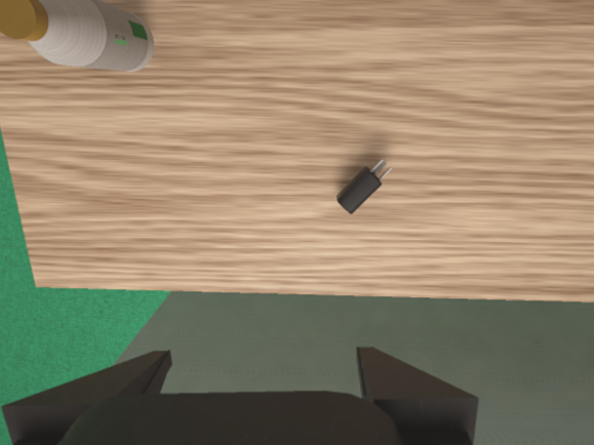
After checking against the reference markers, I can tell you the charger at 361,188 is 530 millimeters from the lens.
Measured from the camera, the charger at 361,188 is 530 millimeters away.
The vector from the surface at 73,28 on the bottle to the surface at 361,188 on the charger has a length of 348 millimeters.
